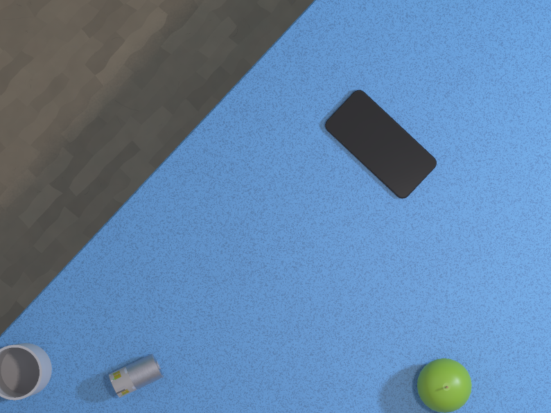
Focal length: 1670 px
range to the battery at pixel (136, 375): 2.11m
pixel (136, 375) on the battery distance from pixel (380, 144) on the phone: 0.43m
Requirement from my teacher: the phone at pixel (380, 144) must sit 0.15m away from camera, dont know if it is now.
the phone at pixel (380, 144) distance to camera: 2.15m
